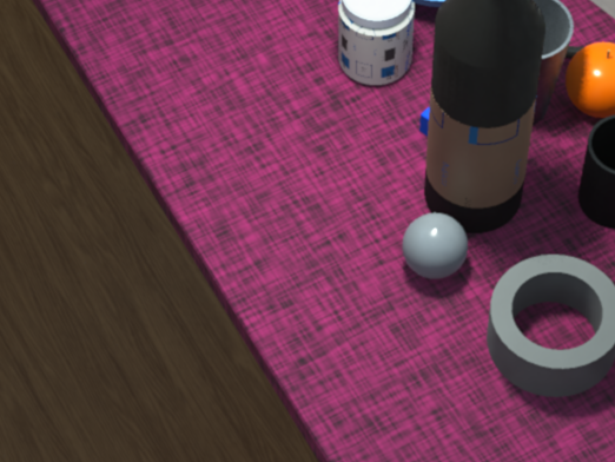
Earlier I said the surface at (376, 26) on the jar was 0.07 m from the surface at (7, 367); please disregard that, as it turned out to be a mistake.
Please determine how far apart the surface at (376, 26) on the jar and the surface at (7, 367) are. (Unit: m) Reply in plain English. The straight-line distance between the surface at (376, 26) on the jar and the surface at (7, 367) is 1.11 m.
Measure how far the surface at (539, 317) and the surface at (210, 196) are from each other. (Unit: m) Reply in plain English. Between the surface at (539, 317) and the surface at (210, 196), the distance is 0.31 m.
